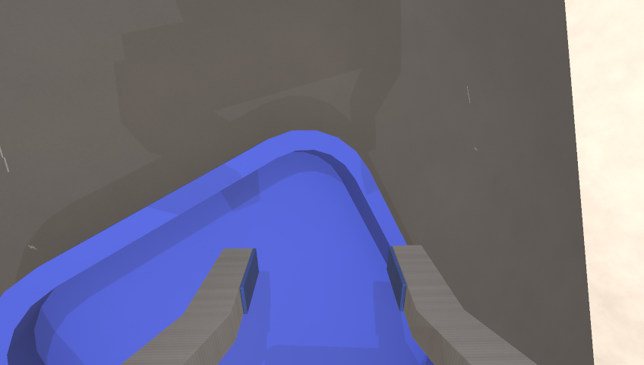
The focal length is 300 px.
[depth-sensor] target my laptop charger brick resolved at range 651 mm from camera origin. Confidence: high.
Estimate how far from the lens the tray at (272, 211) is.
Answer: 124 mm
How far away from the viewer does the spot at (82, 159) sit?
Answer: 103 mm
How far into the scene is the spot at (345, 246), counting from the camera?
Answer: 137 mm
